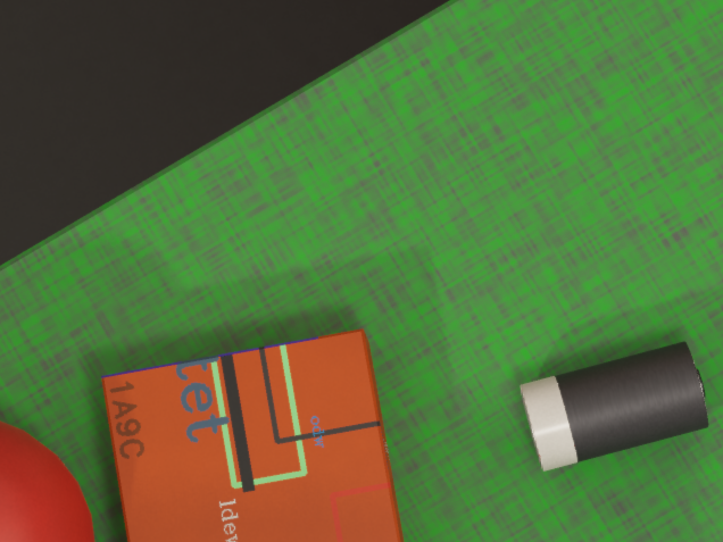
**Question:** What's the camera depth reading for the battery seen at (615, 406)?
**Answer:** Approx. 833 mm.

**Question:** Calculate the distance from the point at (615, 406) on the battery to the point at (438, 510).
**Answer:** Approx. 64 mm.

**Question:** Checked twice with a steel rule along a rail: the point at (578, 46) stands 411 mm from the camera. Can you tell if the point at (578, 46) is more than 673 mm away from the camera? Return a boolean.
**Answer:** False

